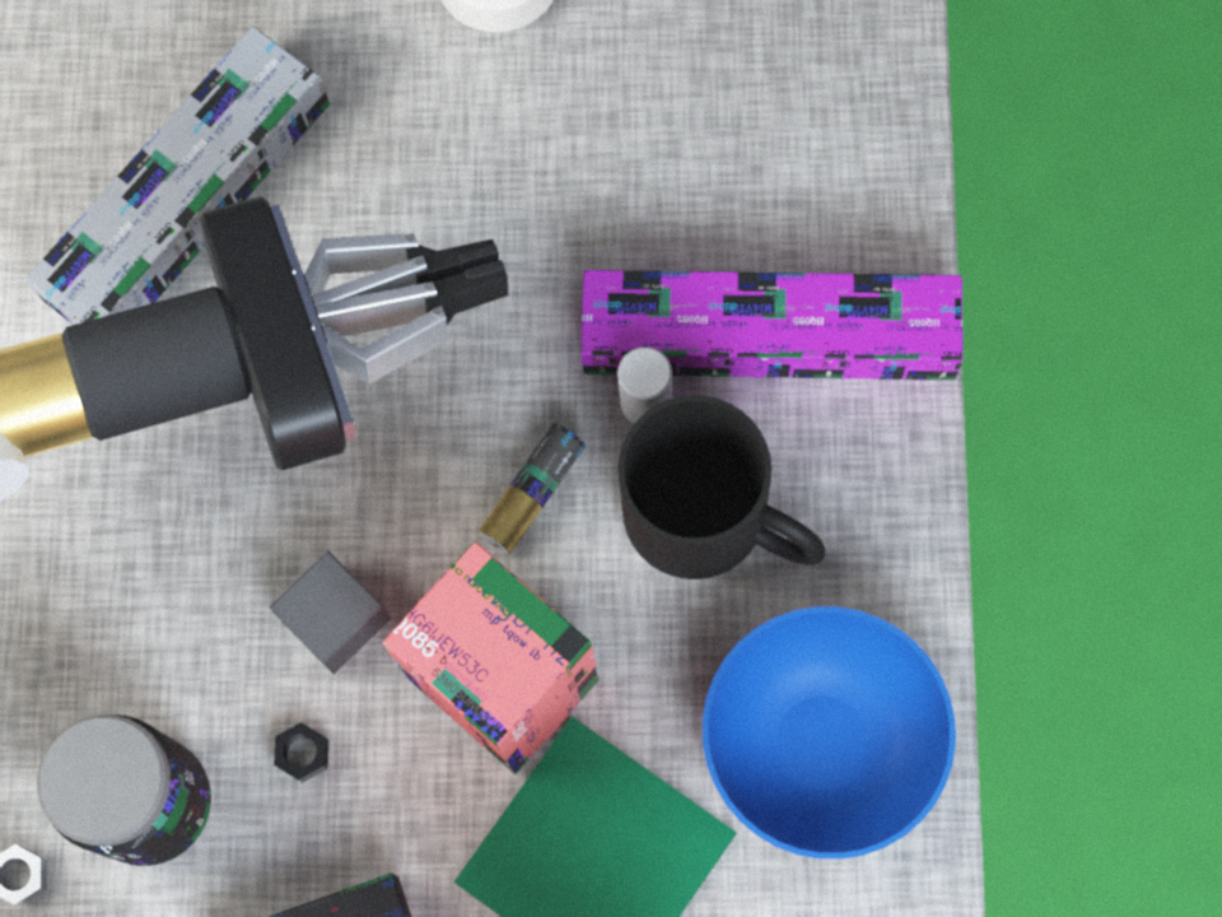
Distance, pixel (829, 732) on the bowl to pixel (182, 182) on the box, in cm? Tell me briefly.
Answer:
They're about 44.5cm apart.
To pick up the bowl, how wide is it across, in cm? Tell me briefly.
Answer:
roughly 12.4cm
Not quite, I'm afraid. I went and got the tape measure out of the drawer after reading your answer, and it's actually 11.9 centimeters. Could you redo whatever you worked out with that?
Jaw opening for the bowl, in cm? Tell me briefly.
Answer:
11.9cm wide.
